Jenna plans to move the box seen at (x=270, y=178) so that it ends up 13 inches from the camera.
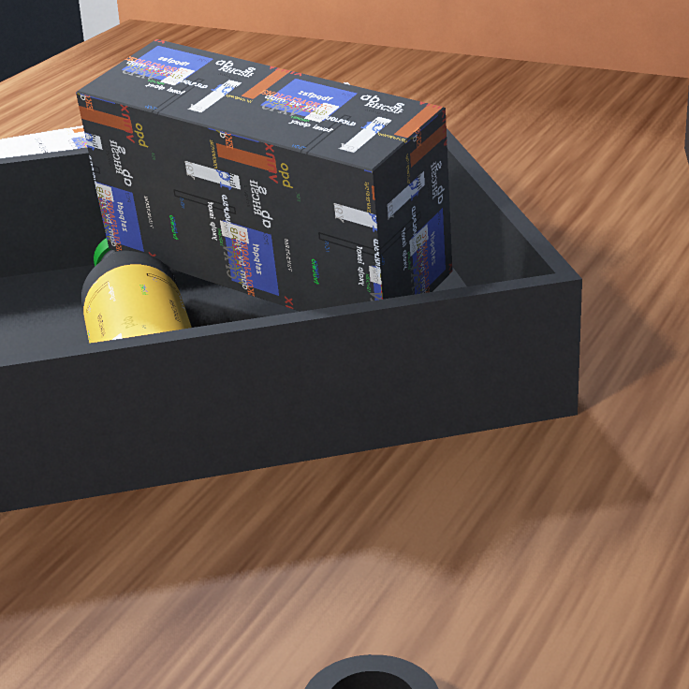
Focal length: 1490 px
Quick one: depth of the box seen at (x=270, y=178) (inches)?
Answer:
28.5
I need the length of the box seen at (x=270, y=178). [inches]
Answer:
7.8
